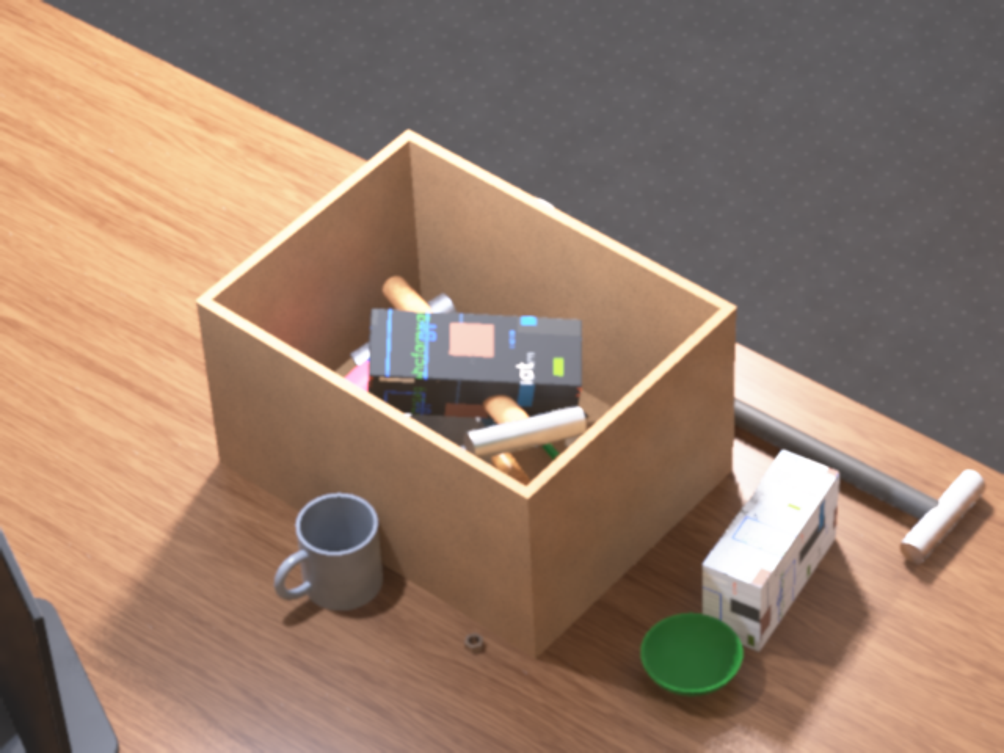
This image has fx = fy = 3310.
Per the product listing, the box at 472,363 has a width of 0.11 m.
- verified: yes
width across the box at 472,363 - 0.11 m
